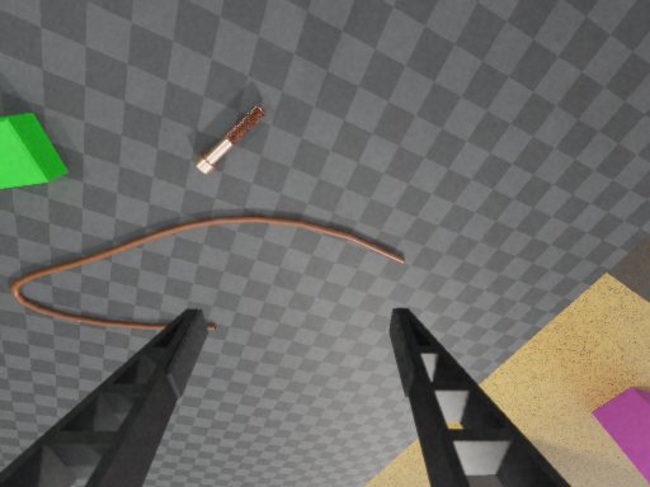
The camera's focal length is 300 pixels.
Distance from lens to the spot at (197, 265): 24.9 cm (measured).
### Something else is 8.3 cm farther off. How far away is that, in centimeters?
33.2 cm

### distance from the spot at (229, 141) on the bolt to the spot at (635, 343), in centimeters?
226.9 cm

